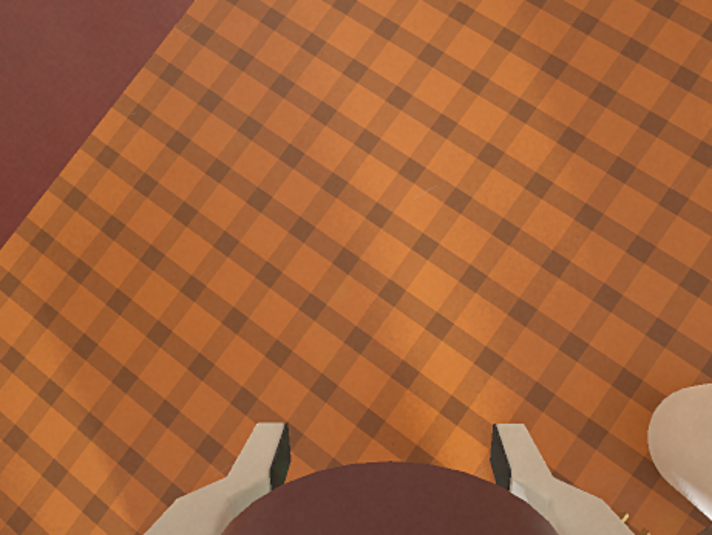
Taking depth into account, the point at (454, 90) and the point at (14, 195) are 115 cm apart.
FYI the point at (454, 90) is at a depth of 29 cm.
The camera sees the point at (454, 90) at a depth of 29 cm.
